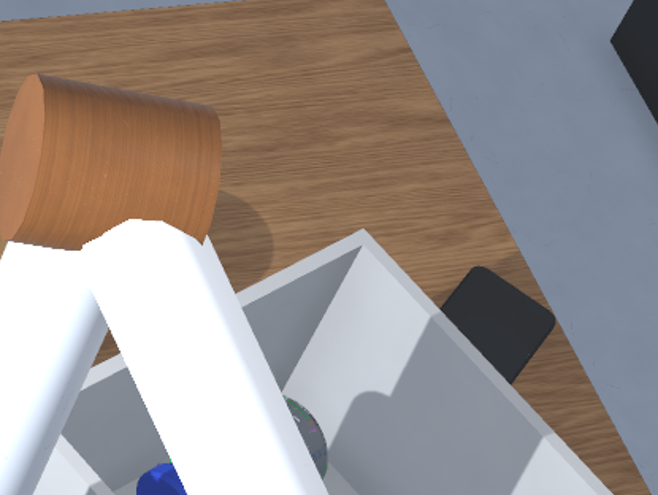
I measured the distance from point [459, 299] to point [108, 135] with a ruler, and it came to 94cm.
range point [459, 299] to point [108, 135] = 94cm
